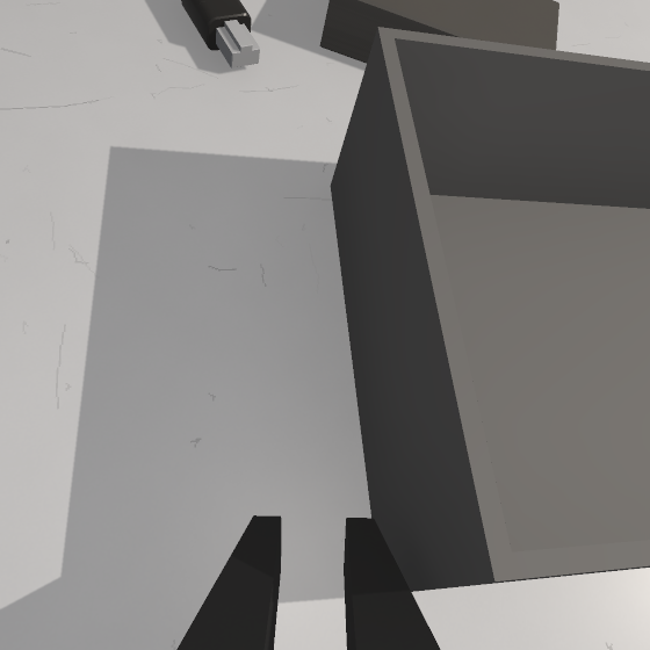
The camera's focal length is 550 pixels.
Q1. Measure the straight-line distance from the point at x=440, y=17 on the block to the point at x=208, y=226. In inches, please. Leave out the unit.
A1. 5

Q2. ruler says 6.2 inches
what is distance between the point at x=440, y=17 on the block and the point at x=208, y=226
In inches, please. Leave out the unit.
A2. 6.2

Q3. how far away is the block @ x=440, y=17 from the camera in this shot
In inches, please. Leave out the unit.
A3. 10.5

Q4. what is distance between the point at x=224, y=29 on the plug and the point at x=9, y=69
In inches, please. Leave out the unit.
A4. 3.8

